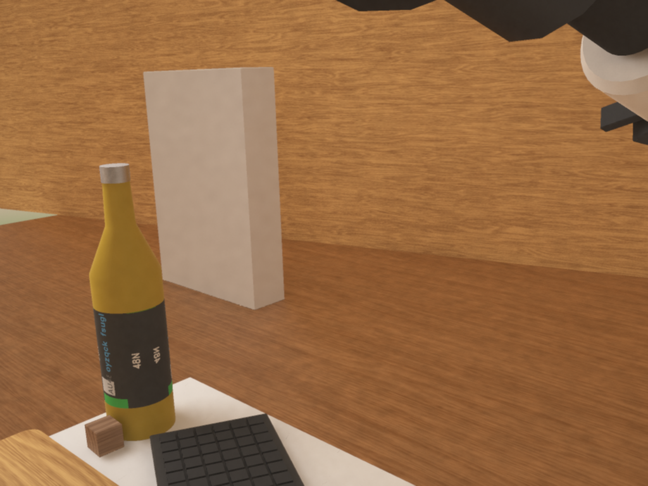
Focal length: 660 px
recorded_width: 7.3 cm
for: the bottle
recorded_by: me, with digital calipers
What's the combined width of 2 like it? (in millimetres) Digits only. 146
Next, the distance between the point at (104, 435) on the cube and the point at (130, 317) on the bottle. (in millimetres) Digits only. 129
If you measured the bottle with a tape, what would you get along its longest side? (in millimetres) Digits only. 304
